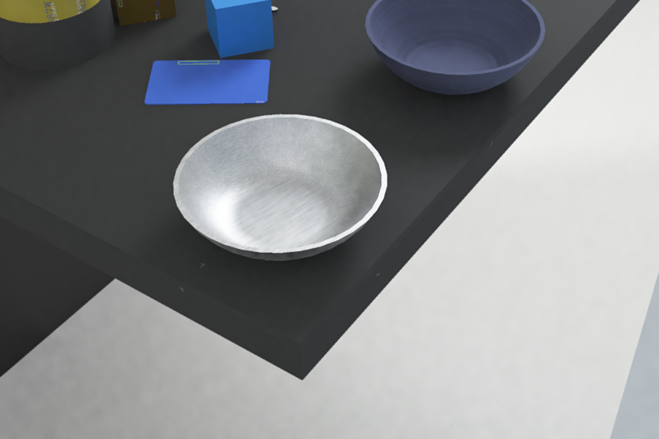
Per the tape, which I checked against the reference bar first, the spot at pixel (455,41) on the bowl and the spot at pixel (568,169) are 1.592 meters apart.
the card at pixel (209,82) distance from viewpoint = 0.85 meters.
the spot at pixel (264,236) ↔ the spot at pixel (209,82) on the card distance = 0.199 meters.
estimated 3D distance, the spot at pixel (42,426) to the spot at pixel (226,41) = 1.228 meters.
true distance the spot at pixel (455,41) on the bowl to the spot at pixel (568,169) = 1.592 meters.
